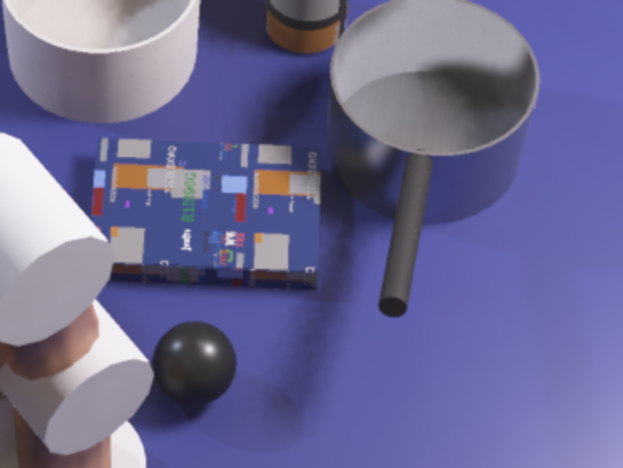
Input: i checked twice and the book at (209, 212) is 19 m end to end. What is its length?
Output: It looks closer to 19 cm, so I'd double-check that 19 m.
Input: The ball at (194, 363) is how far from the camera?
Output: Roughly 179 cm from the viewpoint.
